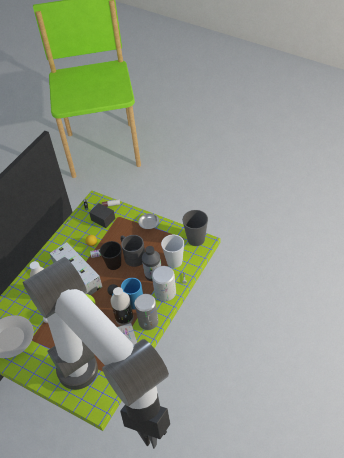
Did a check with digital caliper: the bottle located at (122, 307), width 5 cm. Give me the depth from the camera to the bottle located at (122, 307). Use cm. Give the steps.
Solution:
Real size ≈ 5.0 cm (your figure)
Edges: (112, 308), (130, 303)
Size in the image = √((130 − 112)² + (308 − 303)²) = 19 px
Focal length ≈ 560 px
Distance from the camera = focal length × real size ÷ size in the image = 560 × 5.0 ÷ 19 = 147.4 cm
